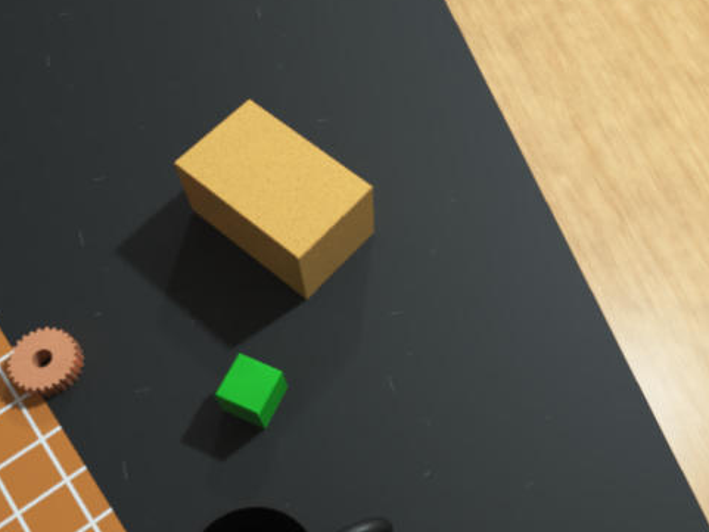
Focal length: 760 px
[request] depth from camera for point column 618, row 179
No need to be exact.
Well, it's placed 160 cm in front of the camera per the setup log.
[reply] 160 cm
